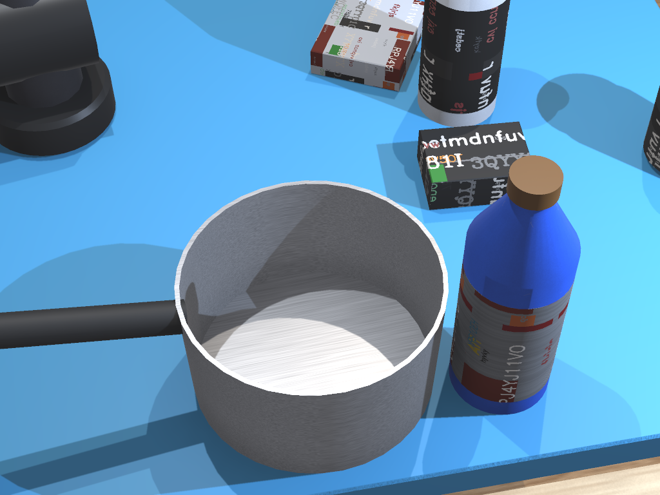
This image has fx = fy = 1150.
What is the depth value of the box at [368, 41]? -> About 38.2 inches.
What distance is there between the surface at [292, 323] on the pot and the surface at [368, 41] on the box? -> Approximately 11.2 inches.
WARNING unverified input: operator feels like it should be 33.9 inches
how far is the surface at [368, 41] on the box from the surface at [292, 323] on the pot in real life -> Close to 11.2 inches.
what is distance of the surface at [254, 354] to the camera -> 31.1 inches, roughly.
